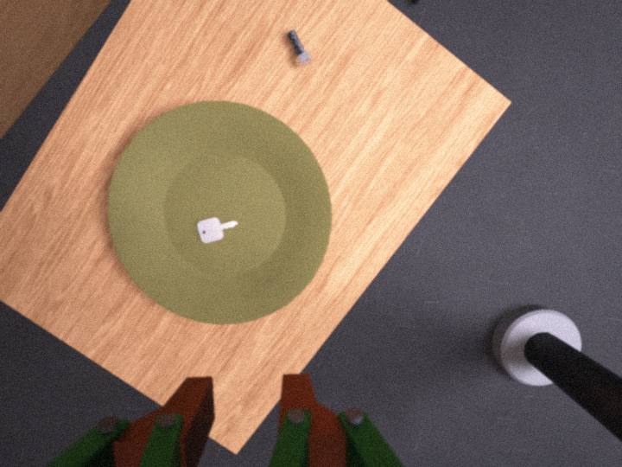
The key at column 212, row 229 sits 38.3 cm from the camera.
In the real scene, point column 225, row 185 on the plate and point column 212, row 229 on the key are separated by 5 cm, point to point.
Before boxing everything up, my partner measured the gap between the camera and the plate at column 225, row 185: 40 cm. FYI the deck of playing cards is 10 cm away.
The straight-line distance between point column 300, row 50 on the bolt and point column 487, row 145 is 23.5 cm.
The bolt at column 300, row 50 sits 37.3 cm from the camera.
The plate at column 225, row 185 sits 40 cm from the camera.
